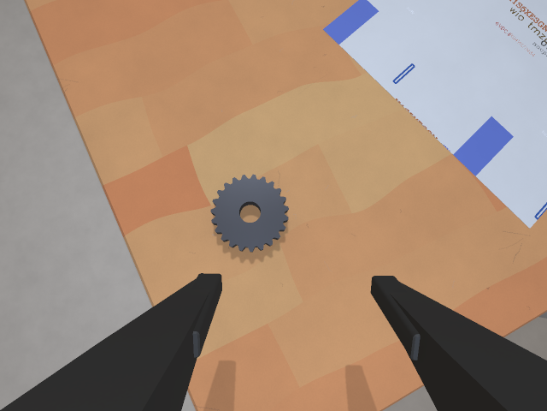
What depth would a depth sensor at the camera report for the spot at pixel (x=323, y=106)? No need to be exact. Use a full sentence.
The spot at pixel (x=323, y=106) is at a depth of 23 cm.
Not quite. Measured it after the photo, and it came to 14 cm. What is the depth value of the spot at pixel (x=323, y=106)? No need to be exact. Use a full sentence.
The camera sees the spot at pixel (x=323, y=106) at a depth of 14 cm.
